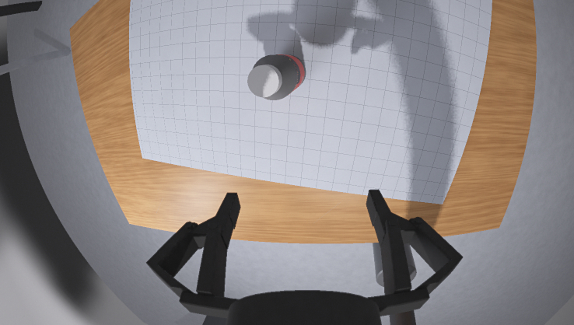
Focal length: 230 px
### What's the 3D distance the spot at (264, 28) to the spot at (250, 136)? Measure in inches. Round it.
6

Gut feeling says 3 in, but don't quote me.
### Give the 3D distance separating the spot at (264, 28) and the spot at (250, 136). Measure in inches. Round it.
6

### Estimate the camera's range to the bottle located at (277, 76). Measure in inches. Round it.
8

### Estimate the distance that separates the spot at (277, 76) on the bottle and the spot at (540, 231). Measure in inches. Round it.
83

